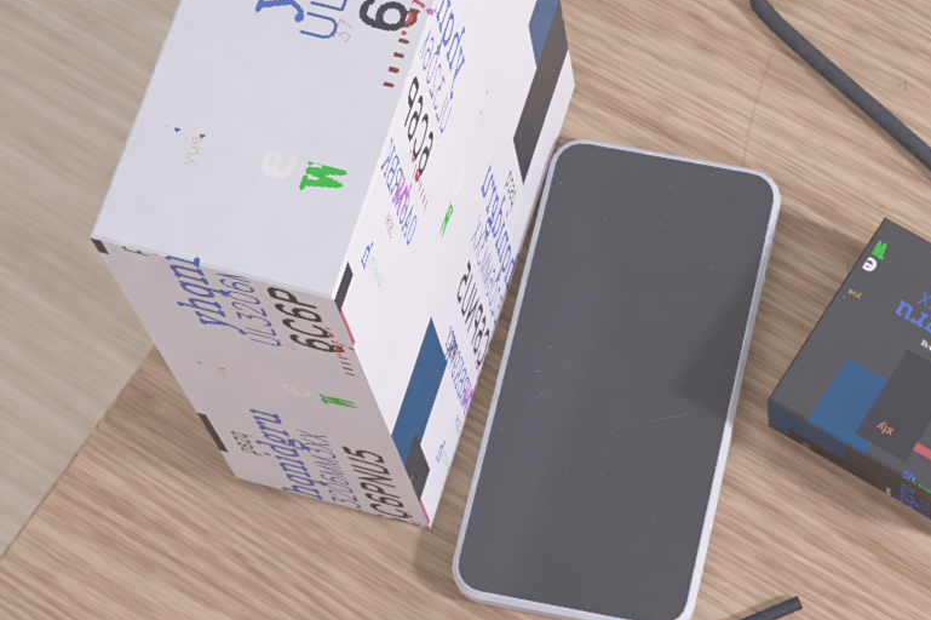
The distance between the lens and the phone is 87.7 cm.
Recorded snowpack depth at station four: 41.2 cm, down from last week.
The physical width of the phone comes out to 7.4 cm.
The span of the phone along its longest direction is 15.4 cm.
